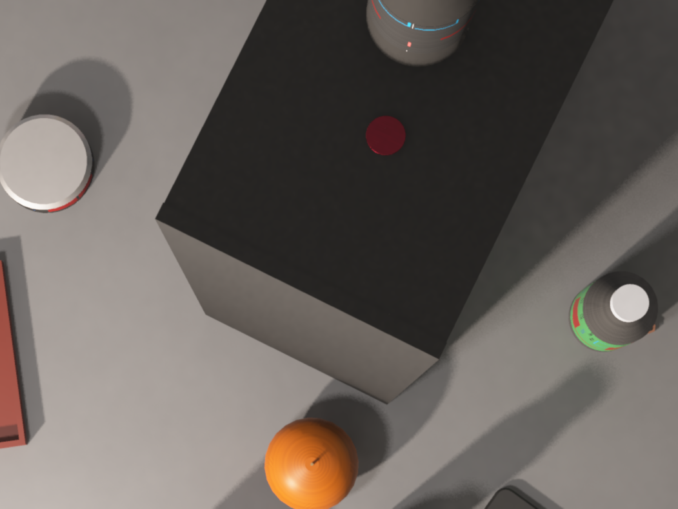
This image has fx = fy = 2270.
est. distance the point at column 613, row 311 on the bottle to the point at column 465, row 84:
0.6 m
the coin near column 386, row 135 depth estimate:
1.3 m
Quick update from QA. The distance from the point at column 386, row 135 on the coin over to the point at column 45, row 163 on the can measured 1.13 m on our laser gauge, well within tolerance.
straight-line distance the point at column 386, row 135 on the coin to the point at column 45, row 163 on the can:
1.13 m
